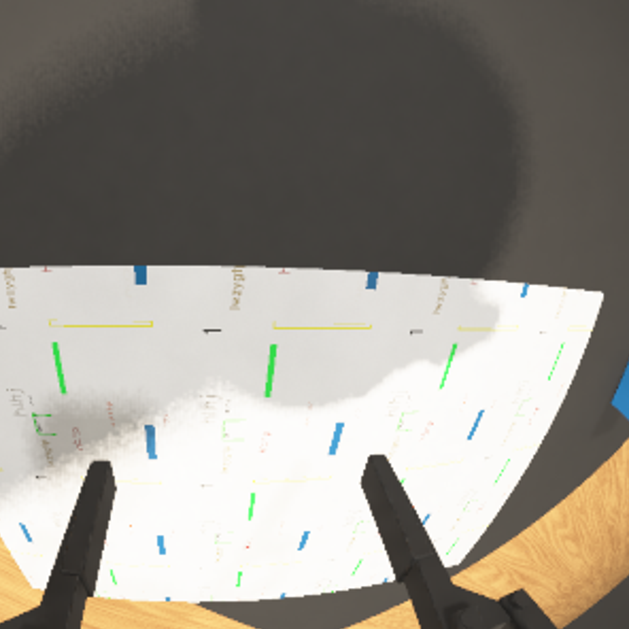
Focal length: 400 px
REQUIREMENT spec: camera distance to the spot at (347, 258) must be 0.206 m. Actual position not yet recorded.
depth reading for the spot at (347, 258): 0.122 m
